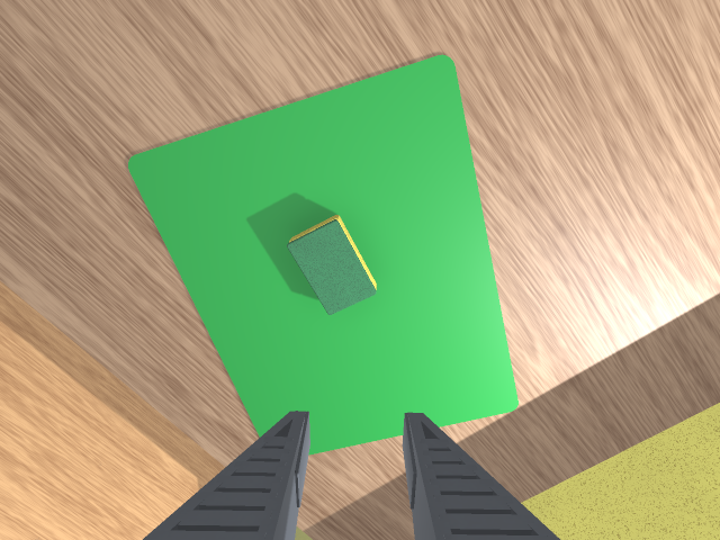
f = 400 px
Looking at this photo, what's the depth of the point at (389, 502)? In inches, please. The point at (389, 502) sits about 22.1 in away.
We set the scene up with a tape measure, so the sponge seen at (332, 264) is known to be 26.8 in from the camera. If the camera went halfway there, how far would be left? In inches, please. Going by the figure you gave, it's 13.4 in.
